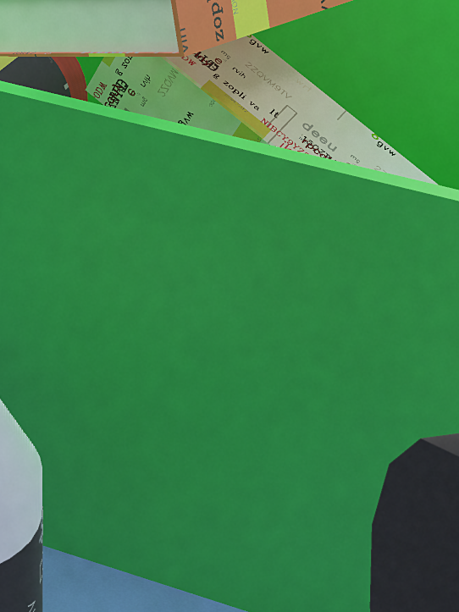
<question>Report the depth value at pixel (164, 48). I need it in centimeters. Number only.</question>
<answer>52.6</answer>
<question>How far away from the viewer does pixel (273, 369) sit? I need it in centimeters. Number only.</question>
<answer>51.4</answer>
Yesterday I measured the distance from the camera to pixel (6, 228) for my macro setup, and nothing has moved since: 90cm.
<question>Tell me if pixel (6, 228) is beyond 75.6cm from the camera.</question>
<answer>Yes.</answer>
